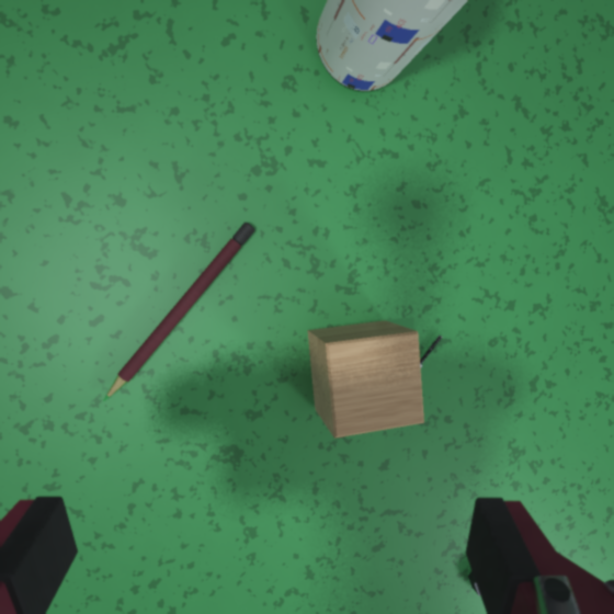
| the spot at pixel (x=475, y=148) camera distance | 28.1 centimeters. |
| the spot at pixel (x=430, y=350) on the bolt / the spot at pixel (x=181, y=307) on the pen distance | 15.1 centimeters. |
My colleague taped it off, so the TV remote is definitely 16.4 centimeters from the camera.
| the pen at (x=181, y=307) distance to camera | 24.9 centimeters. |
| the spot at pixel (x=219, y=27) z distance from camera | 24.7 centimeters. |
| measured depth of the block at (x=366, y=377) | 23 centimeters. |
